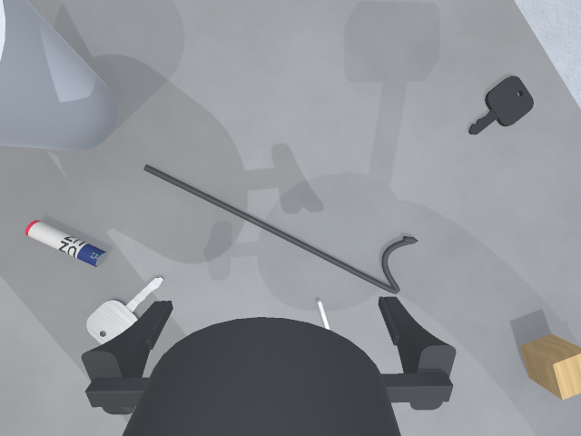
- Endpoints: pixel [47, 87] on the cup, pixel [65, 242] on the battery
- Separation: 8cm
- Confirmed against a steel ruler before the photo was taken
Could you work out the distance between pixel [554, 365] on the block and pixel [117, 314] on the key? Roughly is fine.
23cm

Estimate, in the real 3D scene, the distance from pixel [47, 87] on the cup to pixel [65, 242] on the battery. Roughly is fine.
8cm

